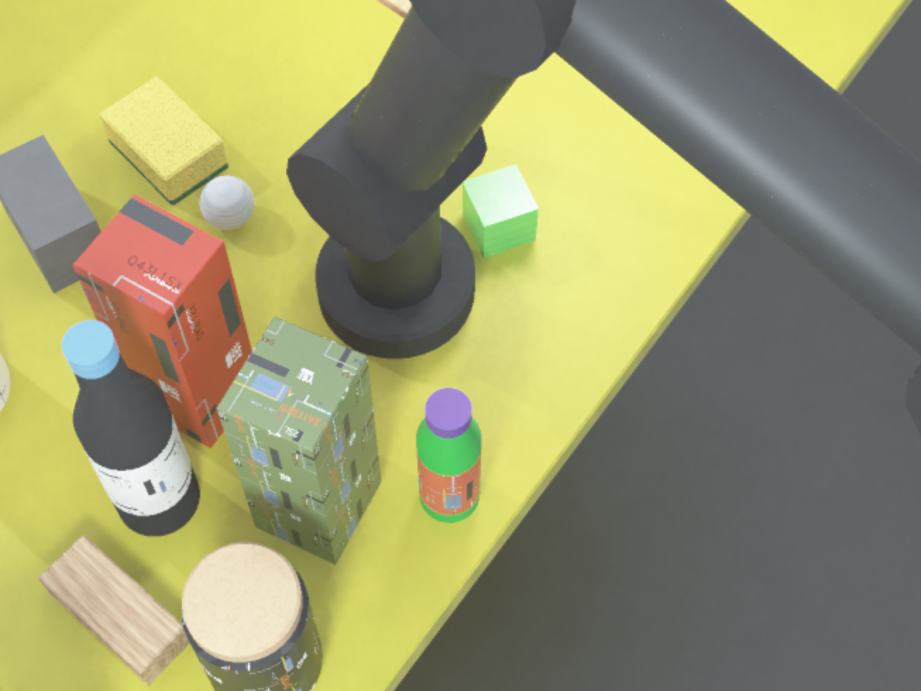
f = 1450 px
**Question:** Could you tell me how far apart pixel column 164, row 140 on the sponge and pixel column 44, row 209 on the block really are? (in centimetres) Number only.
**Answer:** 11.6

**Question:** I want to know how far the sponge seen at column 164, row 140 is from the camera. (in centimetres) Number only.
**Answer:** 115.8

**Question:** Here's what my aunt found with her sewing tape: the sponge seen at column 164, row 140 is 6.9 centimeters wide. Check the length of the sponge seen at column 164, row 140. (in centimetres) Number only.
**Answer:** 10.4

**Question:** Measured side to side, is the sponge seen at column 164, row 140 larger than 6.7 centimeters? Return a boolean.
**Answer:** true

